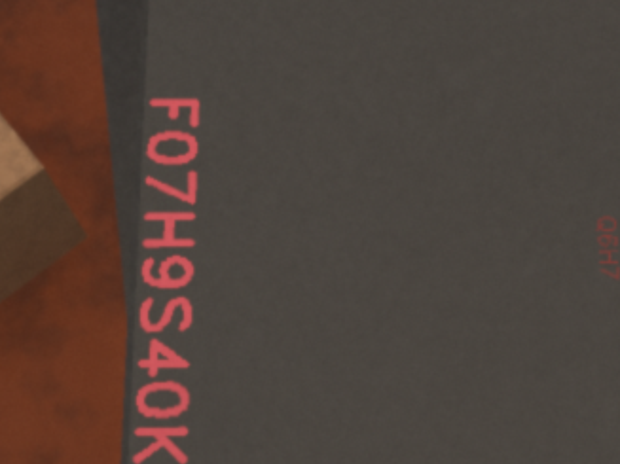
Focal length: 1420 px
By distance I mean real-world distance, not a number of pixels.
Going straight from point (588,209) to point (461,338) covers 17 millimetres.
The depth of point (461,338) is 125 millimetres.
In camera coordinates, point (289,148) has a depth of 132 millimetres.
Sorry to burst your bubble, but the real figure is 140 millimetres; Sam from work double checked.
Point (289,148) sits 140 millimetres from the camera.
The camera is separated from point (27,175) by 326 millimetres.
